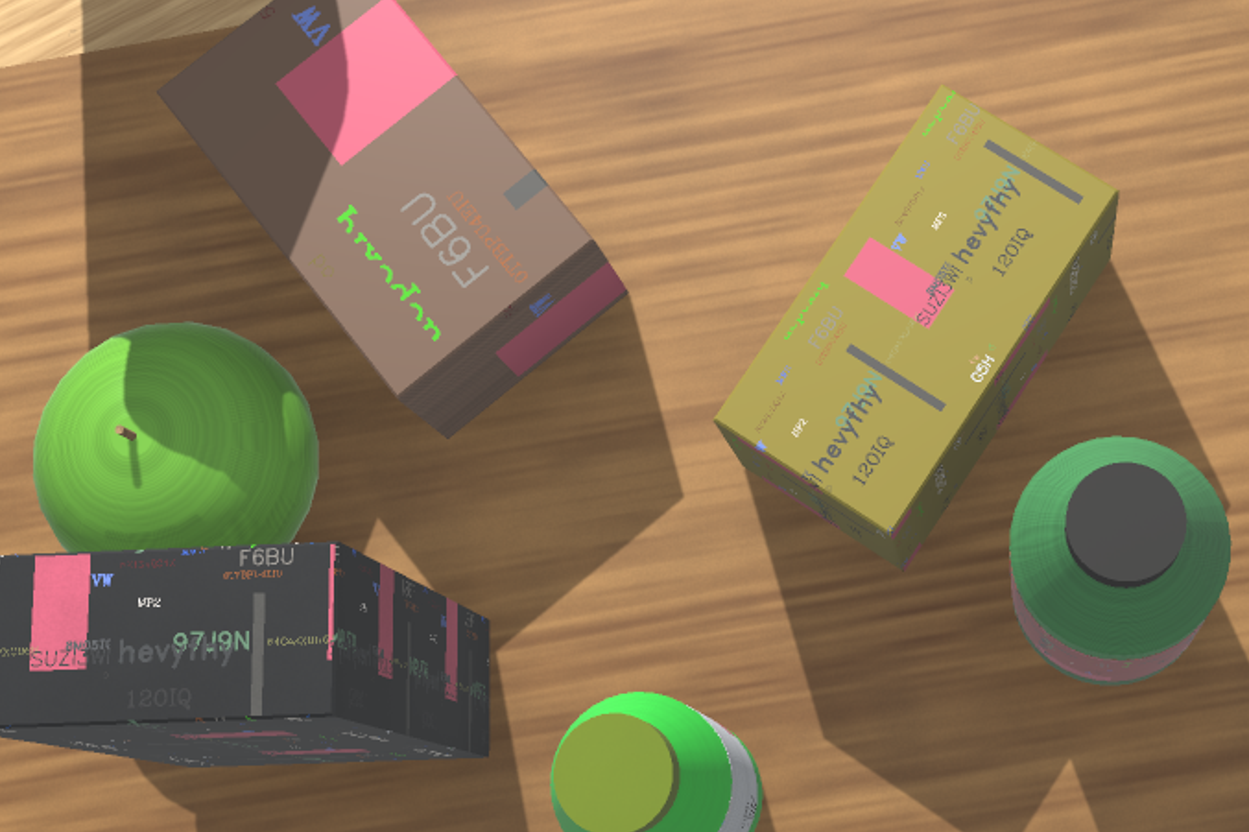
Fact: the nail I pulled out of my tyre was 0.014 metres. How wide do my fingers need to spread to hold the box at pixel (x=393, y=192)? Approximately 0.073 metres.
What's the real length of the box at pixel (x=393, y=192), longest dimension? Maybe 0.136 metres.
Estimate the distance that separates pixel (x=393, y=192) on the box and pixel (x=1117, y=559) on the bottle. About 0.248 metres apart.
